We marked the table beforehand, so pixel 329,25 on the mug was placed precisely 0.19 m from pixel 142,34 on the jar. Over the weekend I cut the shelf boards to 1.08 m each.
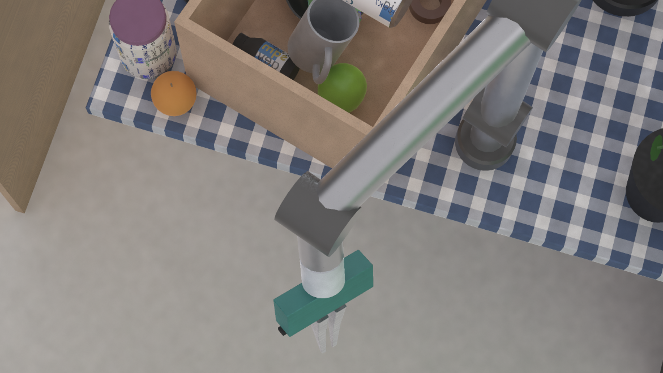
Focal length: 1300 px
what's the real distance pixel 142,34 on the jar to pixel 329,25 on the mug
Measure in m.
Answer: 0.19 m
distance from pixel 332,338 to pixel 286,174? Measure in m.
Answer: 0.87 m
